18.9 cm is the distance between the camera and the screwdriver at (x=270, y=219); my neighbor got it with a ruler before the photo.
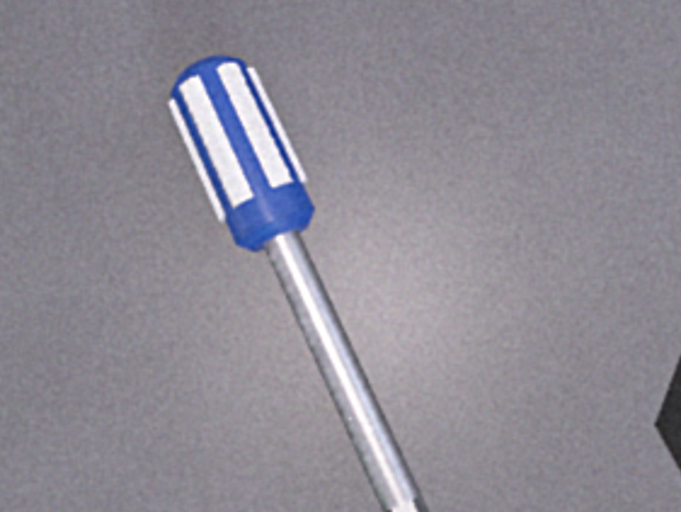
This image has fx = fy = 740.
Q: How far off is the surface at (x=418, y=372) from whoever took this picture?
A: 20.9 cm
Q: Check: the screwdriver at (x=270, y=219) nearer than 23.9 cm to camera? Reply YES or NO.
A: YES
